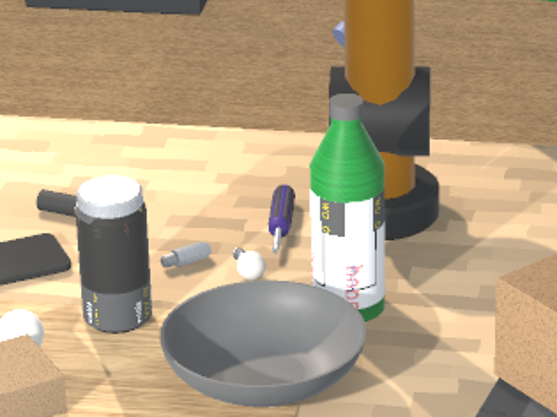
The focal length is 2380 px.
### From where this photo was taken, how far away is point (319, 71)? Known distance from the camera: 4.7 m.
4.7 m

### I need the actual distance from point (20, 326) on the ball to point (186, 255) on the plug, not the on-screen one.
approx. 0.22 m

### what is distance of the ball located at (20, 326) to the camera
approx. 2.12 m

